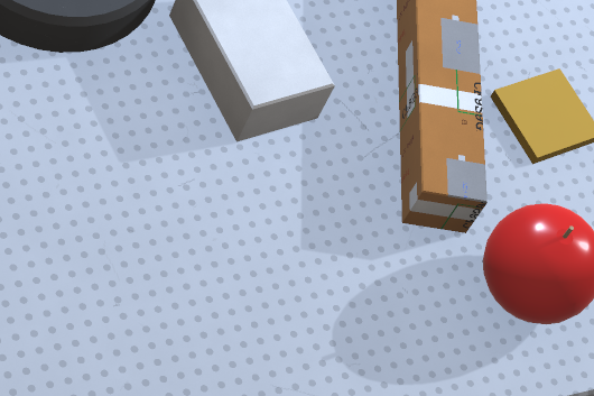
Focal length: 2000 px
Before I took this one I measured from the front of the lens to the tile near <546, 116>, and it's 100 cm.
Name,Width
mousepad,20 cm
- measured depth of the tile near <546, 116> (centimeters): 100
